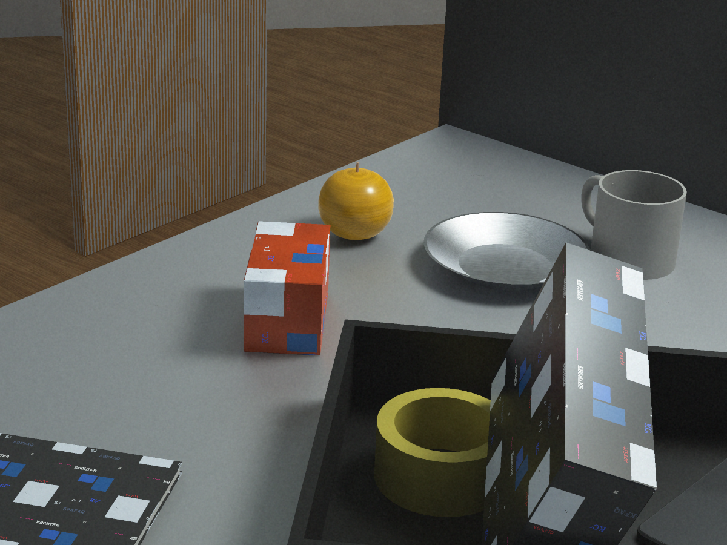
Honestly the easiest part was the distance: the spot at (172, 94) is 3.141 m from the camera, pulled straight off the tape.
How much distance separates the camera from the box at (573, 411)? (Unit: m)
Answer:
0.883 m.
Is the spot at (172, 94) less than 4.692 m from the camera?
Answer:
yep
